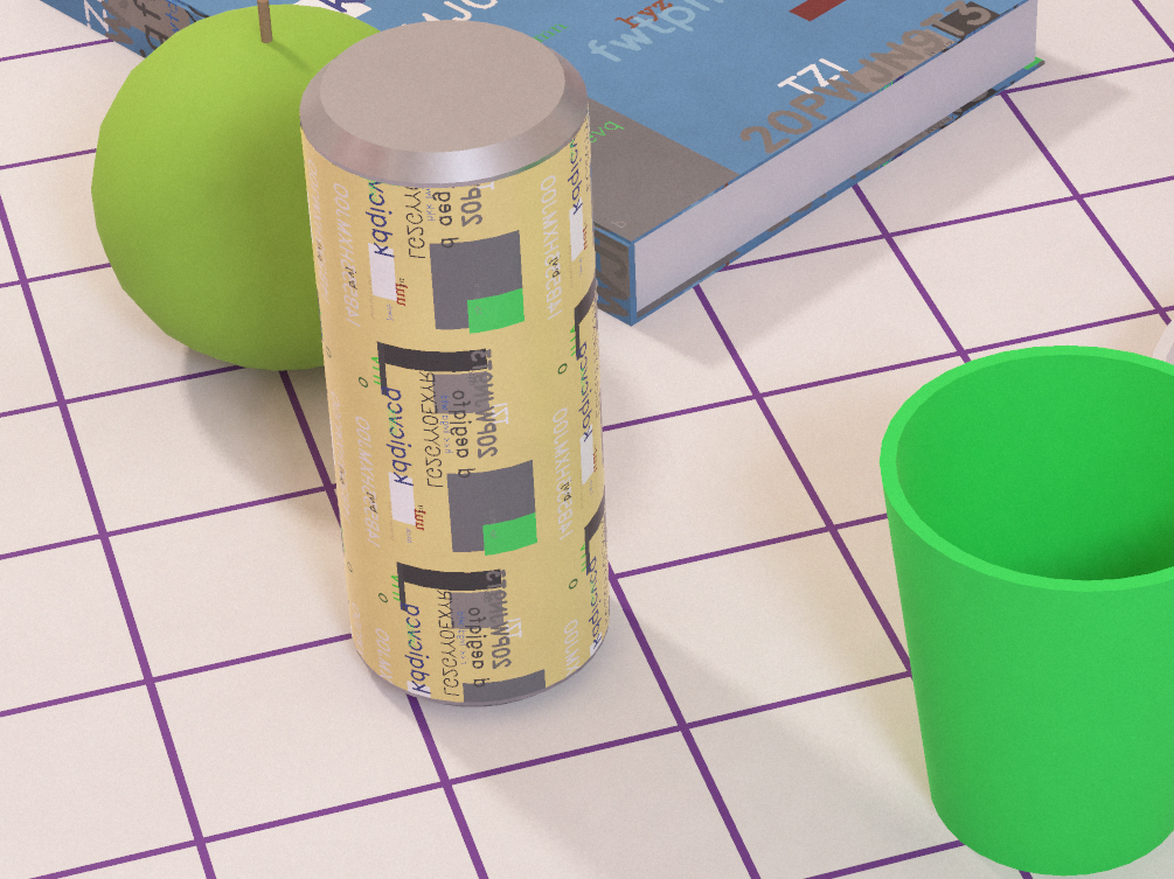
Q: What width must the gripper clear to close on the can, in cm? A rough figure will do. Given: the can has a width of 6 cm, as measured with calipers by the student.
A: 6 cm
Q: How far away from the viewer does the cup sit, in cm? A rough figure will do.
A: 76 cm
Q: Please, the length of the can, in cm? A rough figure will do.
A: 16 cm
